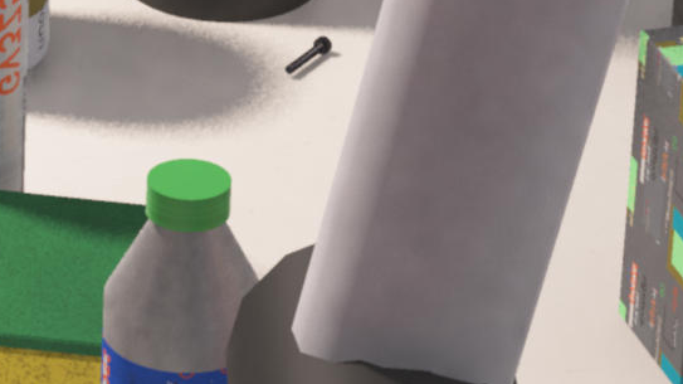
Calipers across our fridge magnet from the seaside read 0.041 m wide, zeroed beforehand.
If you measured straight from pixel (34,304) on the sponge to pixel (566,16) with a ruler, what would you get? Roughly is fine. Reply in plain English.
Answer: Approximately 0.5 m.
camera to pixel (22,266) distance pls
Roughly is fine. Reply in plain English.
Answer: About 2.2 m.
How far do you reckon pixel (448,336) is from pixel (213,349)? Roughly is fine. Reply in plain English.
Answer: 0.2 m or so.
